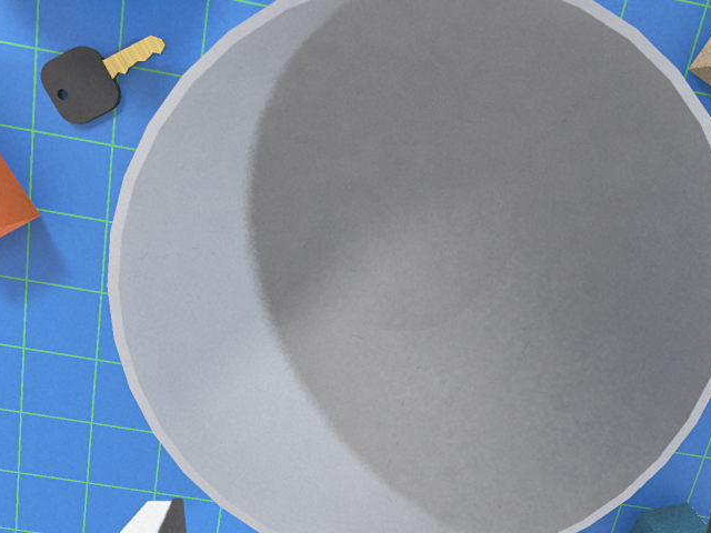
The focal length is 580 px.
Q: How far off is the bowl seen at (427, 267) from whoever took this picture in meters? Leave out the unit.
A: 0.238
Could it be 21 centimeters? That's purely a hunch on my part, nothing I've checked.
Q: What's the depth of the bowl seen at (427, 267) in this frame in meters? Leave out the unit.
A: 0.238
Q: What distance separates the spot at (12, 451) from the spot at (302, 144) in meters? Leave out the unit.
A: 0.191
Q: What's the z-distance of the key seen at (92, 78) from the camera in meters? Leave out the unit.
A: 0.221
